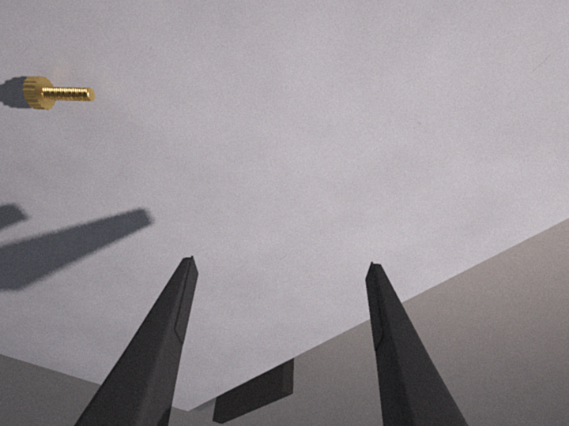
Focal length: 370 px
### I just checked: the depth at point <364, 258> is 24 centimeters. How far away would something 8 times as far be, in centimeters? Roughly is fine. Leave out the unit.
192

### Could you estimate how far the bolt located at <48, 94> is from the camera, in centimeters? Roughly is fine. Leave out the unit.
16

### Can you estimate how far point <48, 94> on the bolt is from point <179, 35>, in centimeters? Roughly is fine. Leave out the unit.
6

